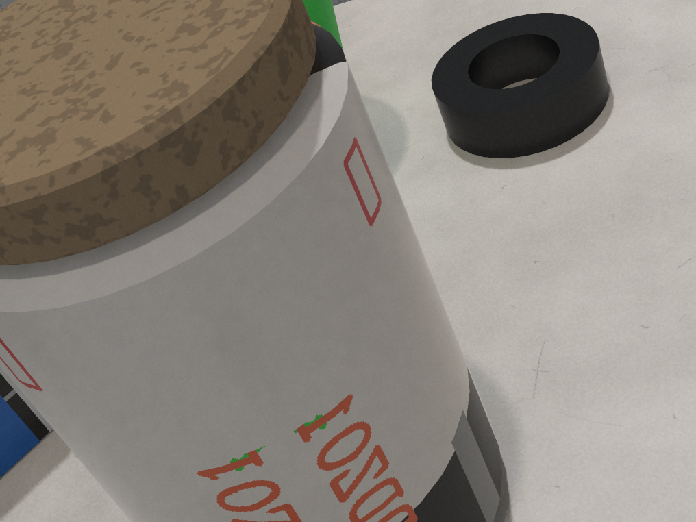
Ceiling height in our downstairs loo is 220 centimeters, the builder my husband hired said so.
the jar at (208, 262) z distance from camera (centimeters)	15.5
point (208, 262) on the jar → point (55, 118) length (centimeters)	3.3
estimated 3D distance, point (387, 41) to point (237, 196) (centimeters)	28.4
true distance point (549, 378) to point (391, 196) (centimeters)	10
